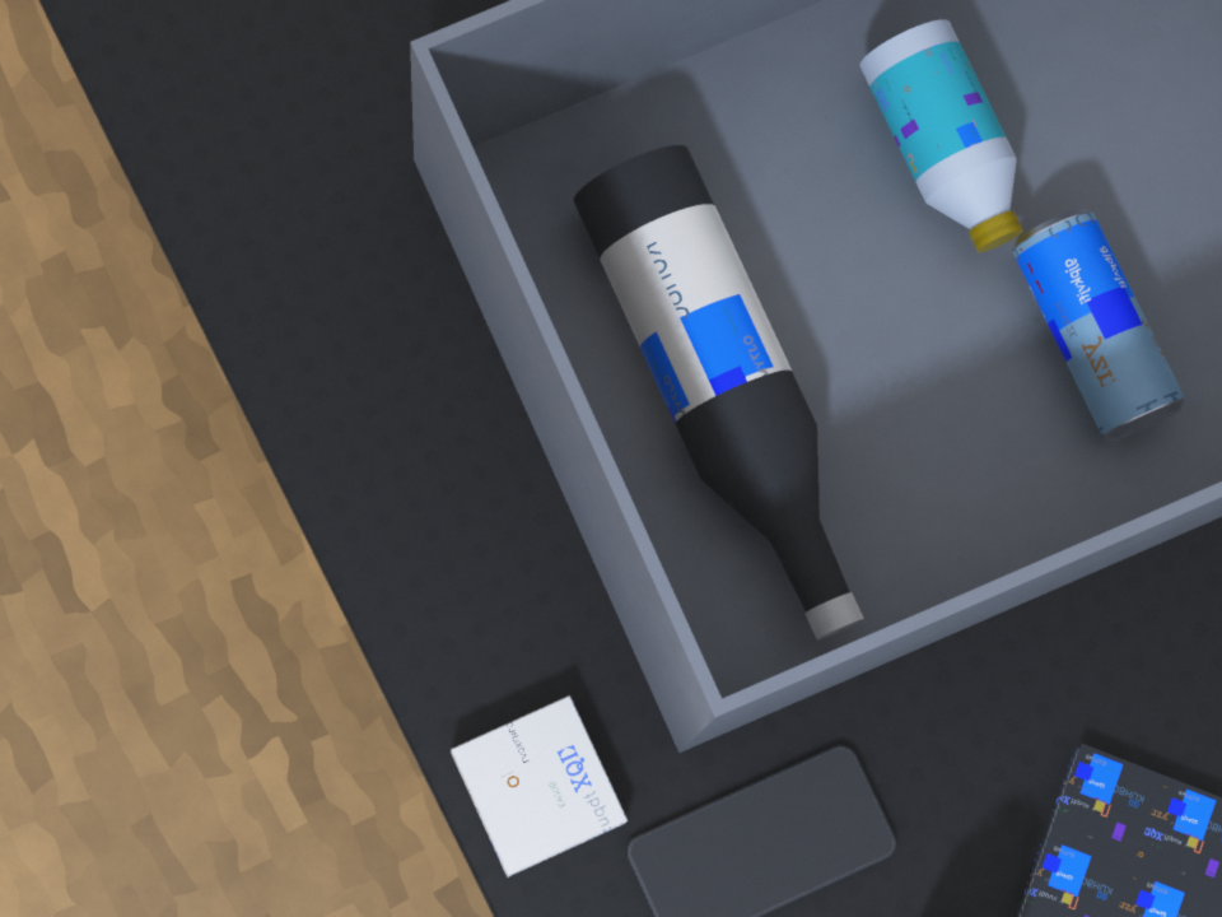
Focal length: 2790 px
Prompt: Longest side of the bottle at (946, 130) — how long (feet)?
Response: 0.5 ft.

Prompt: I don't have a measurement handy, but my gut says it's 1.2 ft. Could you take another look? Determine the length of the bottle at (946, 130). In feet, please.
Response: 0.5 ft.

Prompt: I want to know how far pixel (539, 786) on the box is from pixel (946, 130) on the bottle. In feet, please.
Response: 1.5 ft.

